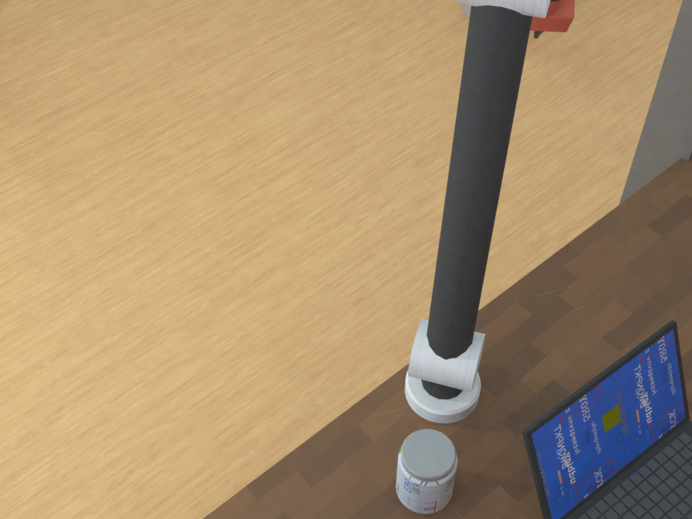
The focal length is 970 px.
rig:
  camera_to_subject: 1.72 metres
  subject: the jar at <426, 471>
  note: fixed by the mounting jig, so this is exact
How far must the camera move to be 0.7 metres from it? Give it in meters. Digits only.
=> 1.02
